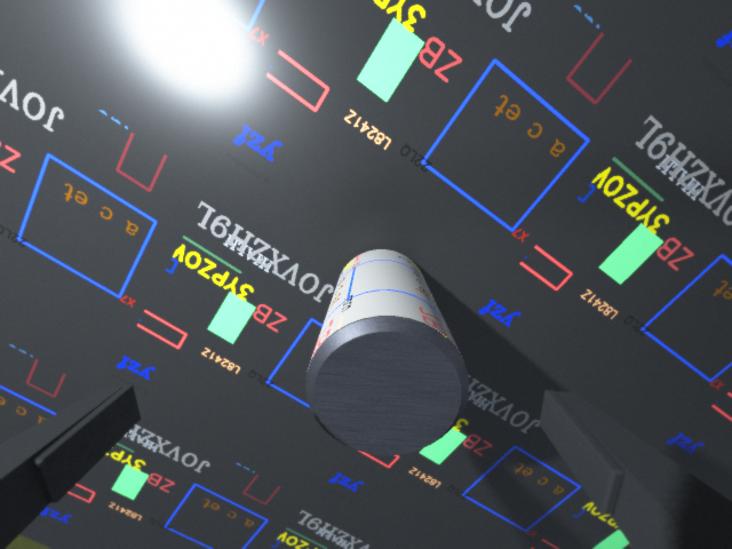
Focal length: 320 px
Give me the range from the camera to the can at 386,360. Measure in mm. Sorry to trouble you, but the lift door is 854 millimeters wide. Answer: 119 millimeters.
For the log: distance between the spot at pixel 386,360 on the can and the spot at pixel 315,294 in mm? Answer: 133 millimeters.
